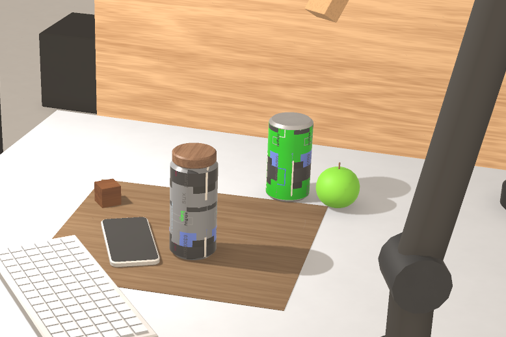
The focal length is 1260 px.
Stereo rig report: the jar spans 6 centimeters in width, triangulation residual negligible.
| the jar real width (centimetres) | 6 |
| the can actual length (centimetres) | 13 |
